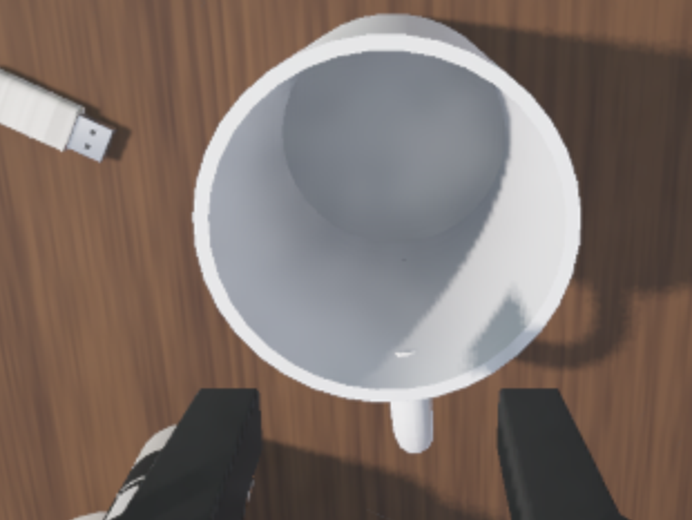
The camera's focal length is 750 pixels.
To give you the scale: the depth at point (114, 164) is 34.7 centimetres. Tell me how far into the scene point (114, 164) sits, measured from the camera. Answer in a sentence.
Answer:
The camera is 34.7 centimetres from point (114, 164).
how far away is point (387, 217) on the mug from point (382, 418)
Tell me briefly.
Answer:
10.8 centimetres
